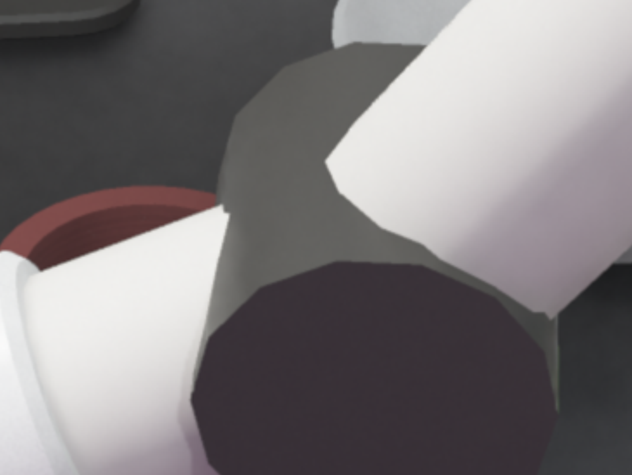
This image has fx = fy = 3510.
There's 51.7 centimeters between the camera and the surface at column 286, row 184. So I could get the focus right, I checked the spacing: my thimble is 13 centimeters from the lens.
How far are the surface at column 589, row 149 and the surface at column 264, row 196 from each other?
6.1 centimeters

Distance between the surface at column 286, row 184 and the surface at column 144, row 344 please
3.1 centimeters

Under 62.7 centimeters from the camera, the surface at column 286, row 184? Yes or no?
yes

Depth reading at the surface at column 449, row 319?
50 centimeters

